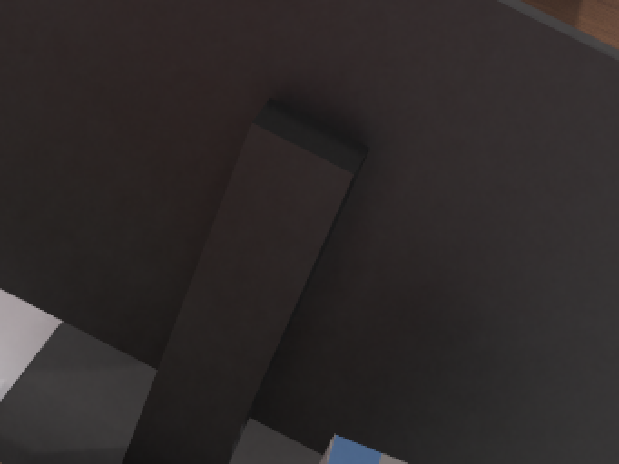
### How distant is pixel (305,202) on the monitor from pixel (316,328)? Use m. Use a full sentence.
Measured in 3D, the distance from pixel (305,202) on the monitor to pixel (316,328) is 0.102 meters.

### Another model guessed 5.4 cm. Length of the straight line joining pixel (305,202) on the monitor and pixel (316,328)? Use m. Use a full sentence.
The vector from pixel (305,202) on the monitor to pixel (316,328) has a length of 0.102 meters.

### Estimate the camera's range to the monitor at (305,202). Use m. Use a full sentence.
The camera sees the monitor at (305,202) at a depth of 0.863 meters.

